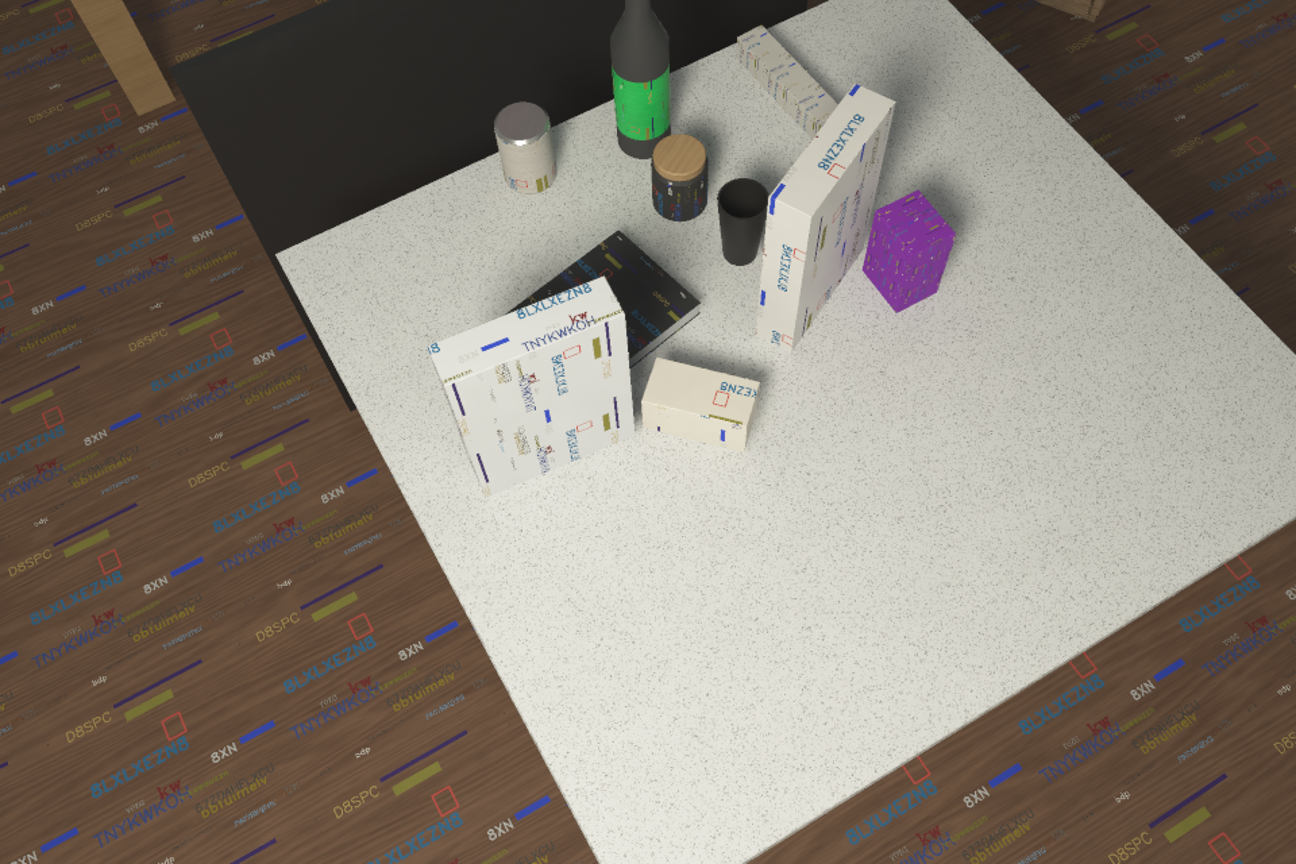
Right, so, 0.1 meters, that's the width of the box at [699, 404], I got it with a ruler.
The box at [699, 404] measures 0.1 meters across.
